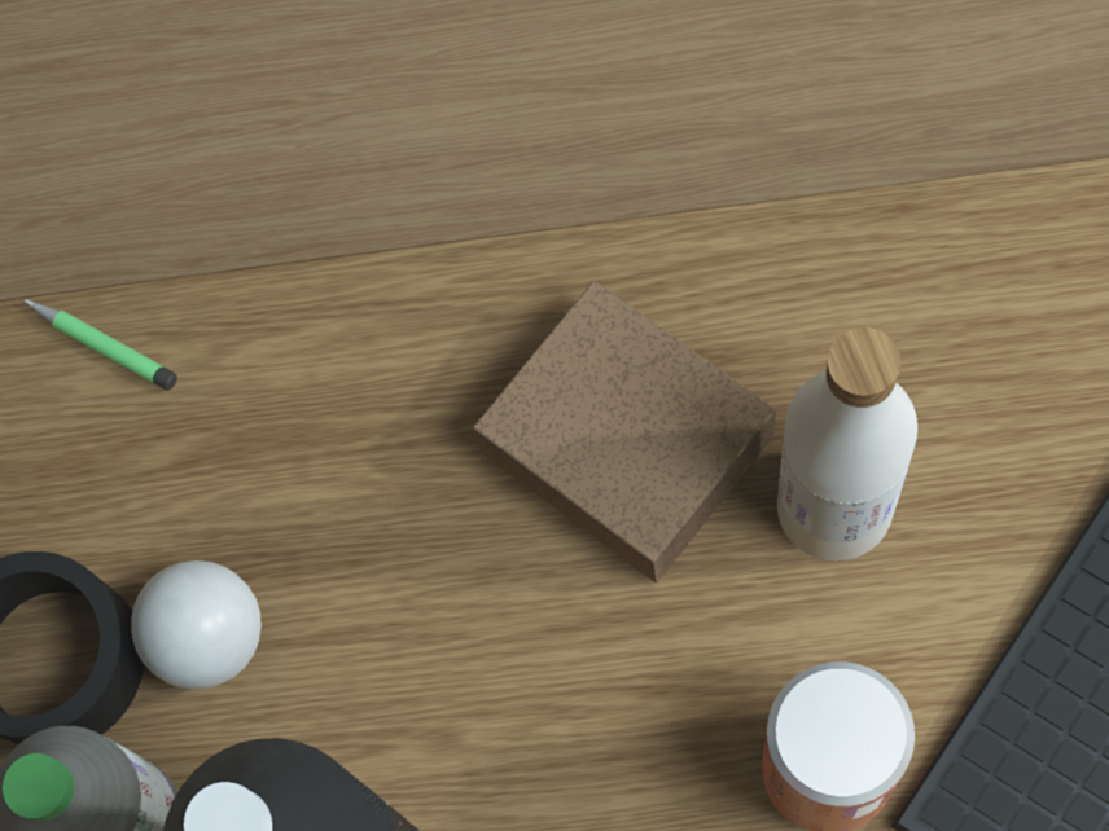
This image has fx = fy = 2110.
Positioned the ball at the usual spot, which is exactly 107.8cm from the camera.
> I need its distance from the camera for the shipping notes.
107.8cm
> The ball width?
6.5cm
